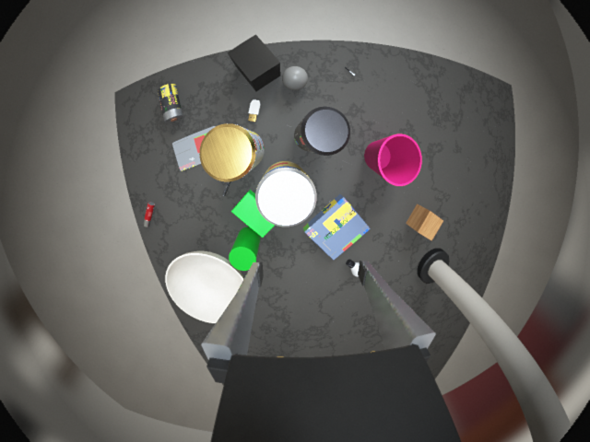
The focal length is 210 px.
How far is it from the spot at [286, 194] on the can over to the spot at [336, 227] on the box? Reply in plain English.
The 3D distance between the spot at [286, 194] on the can and the spot at [336, 227] on the box comes to 14.4 cm.
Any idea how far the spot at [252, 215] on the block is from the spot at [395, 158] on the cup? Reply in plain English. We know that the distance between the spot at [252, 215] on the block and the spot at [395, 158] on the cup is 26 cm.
The spot at [252, 215] on the block and the spot at [395, 158] on the cup are 26 cm apart.
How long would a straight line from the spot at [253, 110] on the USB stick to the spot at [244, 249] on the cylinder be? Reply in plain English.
From the spot at [253, 110] on the USB stick to the spot at [244, 249] on the cylinder it is 21.5 cm.
